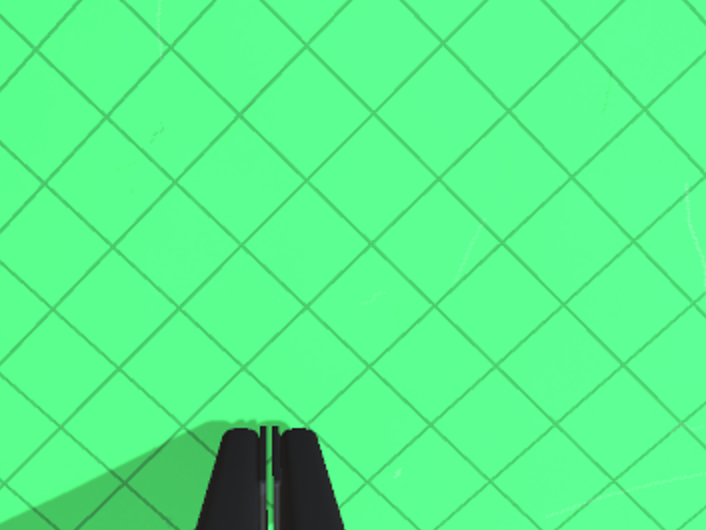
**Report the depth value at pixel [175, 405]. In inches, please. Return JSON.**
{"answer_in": 6.2}

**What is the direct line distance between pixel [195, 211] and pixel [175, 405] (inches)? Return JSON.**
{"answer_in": 1.4}

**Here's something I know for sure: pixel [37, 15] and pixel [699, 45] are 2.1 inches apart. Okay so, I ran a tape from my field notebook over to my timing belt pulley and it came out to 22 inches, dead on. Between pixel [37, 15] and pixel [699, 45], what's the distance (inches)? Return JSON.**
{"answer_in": 2.1}

